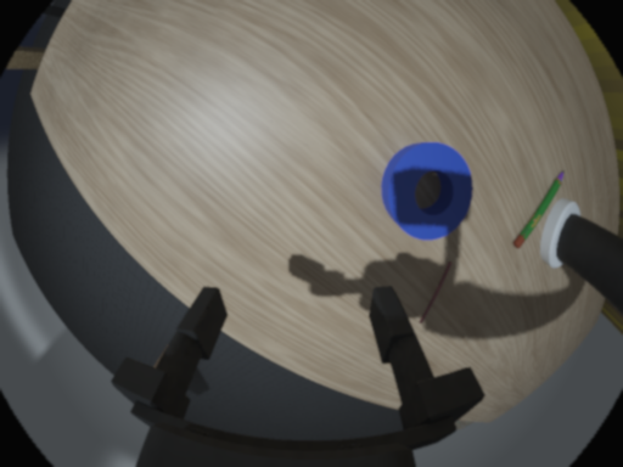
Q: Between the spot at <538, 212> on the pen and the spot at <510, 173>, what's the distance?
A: Roughly 6.5 centimetres.
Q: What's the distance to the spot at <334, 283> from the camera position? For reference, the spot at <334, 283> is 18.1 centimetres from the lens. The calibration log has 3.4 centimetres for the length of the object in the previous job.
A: 18.1 centimetres.
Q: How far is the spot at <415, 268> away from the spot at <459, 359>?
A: Roughly 20.6 centimetres.
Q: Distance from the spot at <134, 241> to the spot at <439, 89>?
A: Roughly 31.7 centimetres.
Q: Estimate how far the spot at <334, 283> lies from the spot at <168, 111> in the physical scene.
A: Roughly 20.6 centimetres.
